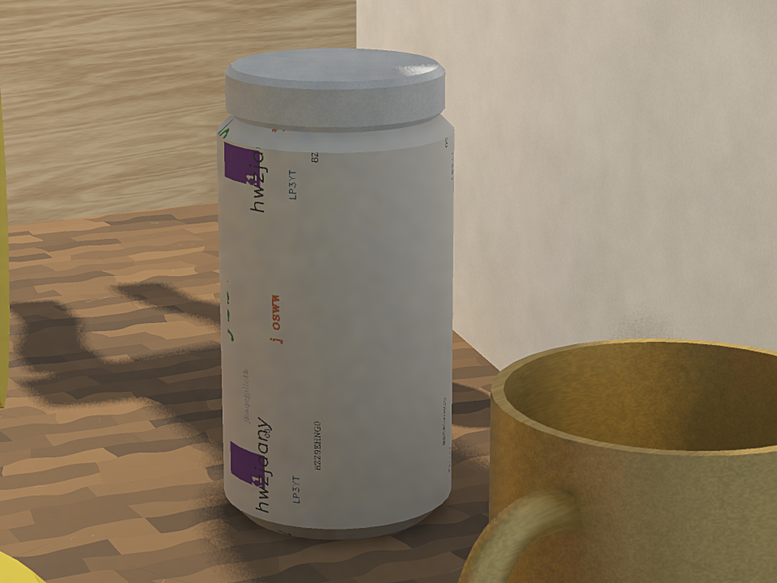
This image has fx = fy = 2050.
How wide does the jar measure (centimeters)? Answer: About 7.1 cm.
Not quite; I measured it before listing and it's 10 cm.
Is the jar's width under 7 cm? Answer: No.
